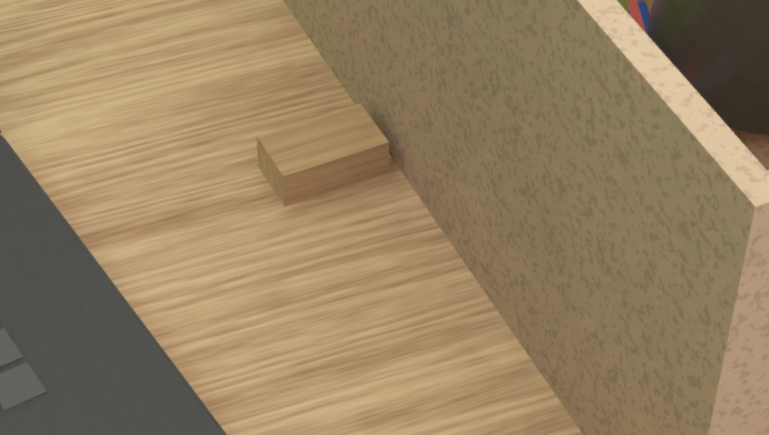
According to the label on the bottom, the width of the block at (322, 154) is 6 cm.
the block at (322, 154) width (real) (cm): 6
